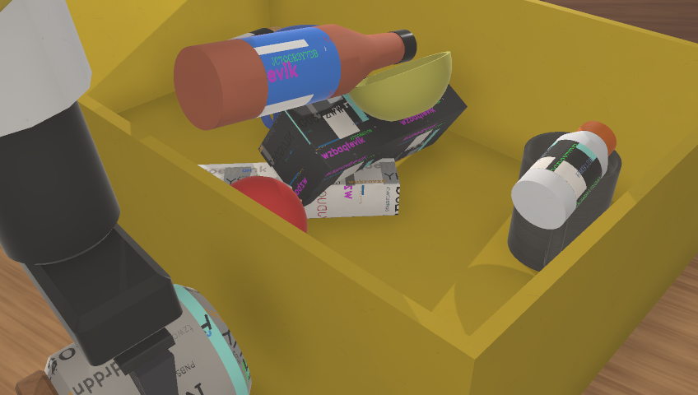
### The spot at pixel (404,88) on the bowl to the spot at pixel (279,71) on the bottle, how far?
4.5 inches

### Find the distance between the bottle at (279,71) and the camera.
19.3 inches

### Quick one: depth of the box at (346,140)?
23.1 inches

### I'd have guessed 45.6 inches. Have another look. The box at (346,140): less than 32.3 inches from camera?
yep

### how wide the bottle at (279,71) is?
2.3 inches

